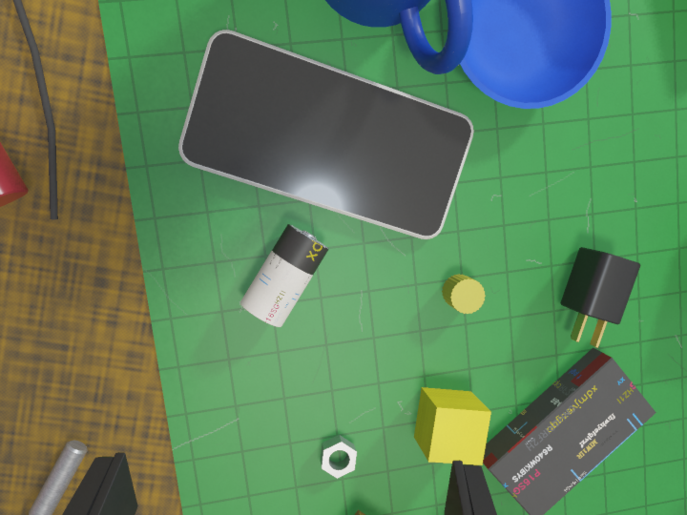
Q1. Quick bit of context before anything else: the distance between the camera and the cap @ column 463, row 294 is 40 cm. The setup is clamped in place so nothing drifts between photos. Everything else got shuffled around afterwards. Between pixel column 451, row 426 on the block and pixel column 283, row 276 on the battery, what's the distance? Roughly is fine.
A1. 15 cm

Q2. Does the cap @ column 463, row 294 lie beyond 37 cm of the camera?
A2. yes

